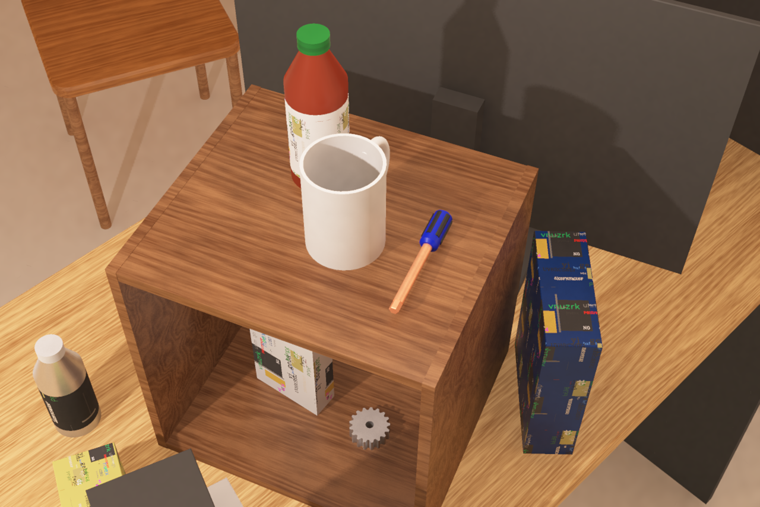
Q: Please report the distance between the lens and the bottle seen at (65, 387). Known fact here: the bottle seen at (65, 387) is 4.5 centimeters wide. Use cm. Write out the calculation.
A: Physical span = 4.5 cm (given)
Edge pixels: (40, 394), (88, 375)
Apparent span = sqrt((88 - 40)^2 + (394 - 375)^2) = 52 px
Focal length ≈ 1030 px
Depth = focal length * physical span / apparent span = 1030 * 4.5 / 52 = 89.1 cm
